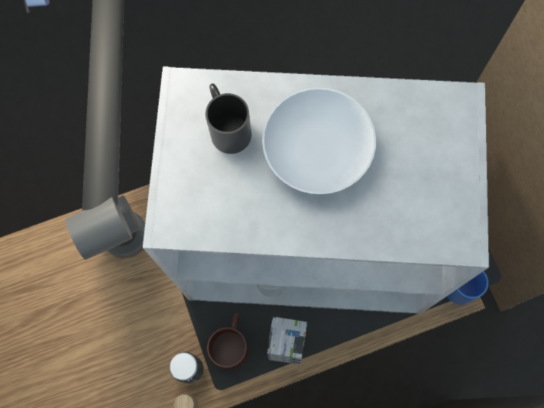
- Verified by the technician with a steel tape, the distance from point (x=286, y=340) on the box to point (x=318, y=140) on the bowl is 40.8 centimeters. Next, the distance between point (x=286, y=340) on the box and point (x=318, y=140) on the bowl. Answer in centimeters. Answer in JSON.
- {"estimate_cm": 40.8}
